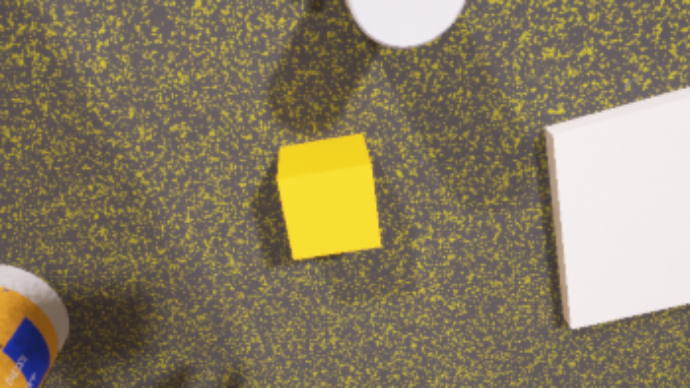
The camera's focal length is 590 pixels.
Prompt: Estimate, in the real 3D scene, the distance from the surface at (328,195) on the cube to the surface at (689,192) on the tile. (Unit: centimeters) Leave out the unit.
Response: 14.3

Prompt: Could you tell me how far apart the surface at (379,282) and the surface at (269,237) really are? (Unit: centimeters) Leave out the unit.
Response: 5.4

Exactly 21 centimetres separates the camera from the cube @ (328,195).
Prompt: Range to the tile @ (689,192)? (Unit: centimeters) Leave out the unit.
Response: 24.7

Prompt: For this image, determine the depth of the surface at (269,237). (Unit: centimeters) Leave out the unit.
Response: 25.2

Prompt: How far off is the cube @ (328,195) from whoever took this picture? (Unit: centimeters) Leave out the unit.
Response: 21

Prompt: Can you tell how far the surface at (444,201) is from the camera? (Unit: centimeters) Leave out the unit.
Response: 25.1

